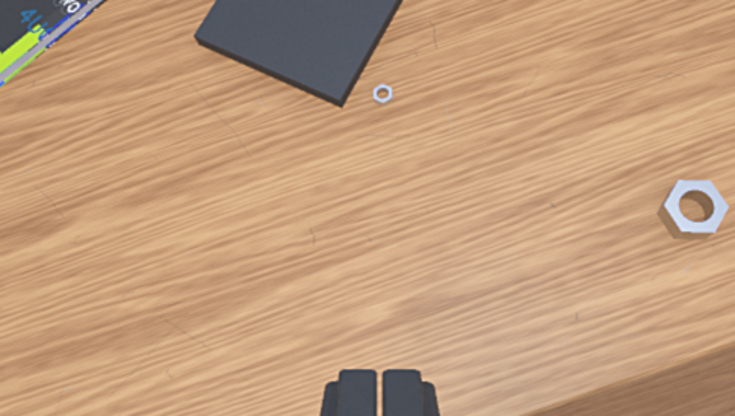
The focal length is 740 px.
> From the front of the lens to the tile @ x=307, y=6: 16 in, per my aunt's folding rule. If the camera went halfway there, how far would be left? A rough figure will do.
8 in
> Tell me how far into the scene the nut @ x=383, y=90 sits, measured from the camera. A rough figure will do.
Around 16 in
